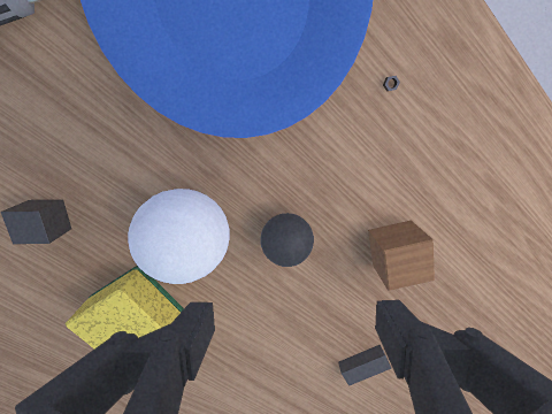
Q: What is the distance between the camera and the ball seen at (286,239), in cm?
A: 20.6
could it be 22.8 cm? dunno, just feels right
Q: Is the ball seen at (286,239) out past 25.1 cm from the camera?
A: No.
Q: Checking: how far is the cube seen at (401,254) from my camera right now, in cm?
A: 21.4
